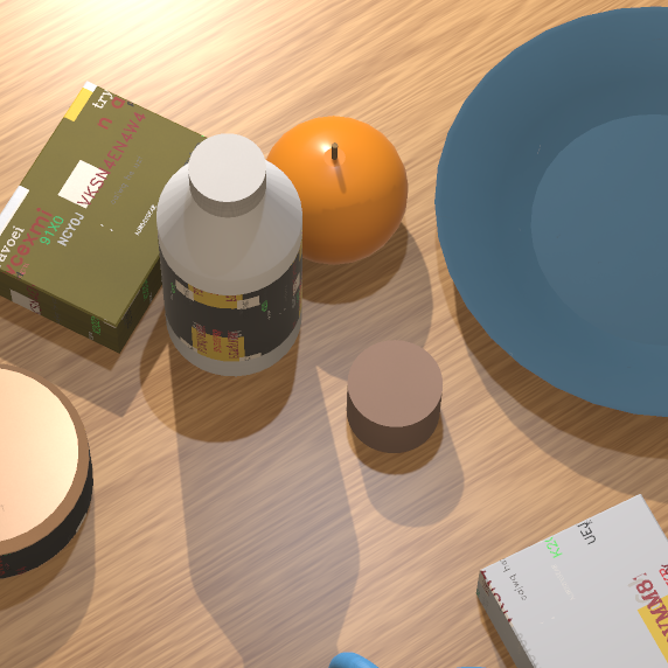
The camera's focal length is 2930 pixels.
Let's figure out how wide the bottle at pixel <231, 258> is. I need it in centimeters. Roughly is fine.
Around 6cm across.

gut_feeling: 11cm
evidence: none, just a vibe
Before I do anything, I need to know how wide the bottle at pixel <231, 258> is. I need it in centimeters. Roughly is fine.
It measures about 6cm.

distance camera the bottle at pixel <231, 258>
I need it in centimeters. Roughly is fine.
Approximately 115cm.

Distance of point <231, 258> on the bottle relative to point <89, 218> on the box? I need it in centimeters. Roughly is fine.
That's roughly 11cm.

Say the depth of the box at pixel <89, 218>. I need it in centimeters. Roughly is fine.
About 123cm.

